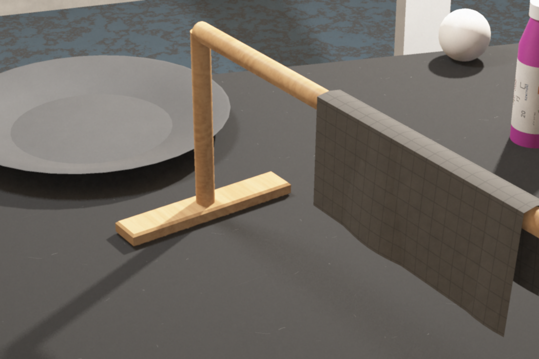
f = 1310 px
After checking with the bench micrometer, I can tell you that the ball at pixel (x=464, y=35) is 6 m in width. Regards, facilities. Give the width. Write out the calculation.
6 m can't be right, so I'll go by the picture.
Depth ≈ 141.2 cm
Endpoints: (438, 35), (490, 35)
Size in the image = 490 - 438 = 52 px
True size = depth × size in the image / focal length = 141.2 × 52 / 1310 = 5.6 cm
